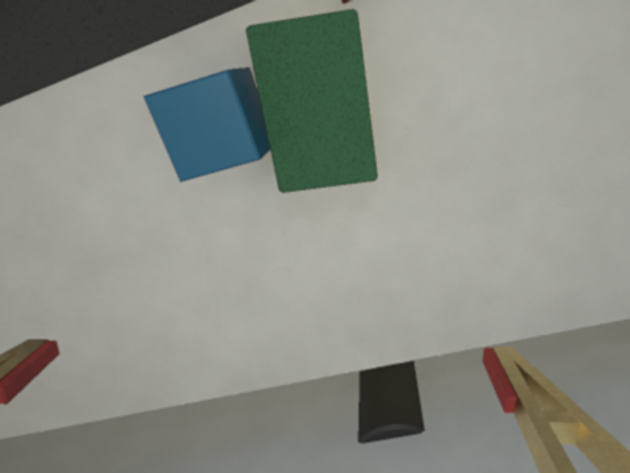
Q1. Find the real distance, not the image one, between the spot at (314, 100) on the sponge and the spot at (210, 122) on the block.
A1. It comes to 7 cm.

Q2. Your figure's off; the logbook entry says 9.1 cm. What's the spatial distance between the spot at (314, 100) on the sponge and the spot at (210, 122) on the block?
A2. It comes to 9.1 cm.

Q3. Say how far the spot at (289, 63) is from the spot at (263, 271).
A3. 22.6 cm

